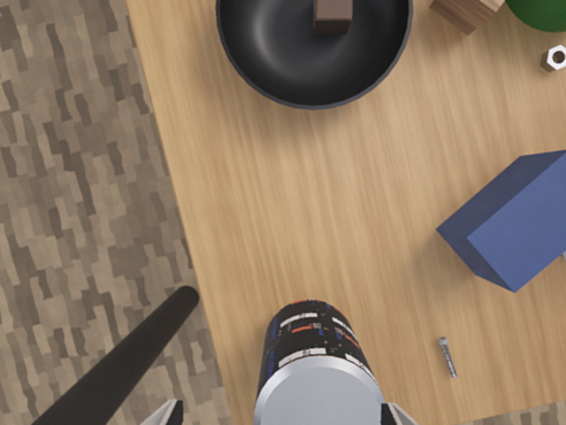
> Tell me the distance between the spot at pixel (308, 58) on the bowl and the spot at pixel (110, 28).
Straight-line distance, the spot at pixel (308, 58) on the bowl to the spot at pixel (110, 28): 47.3 inches.
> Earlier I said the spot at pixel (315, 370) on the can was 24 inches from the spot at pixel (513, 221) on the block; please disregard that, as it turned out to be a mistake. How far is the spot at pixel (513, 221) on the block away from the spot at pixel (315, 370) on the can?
The Euclidean distance from the spot at pixel (513, 221) on the block to the spot at pixel (315, 370) on the can measures 6.6 inches.
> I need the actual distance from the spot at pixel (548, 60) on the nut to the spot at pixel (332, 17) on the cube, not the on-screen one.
The vector from the spot at pixel (548, 60) on the nut to the spot at pixel (332, 17) on the cube has a length of 6.8 inches.
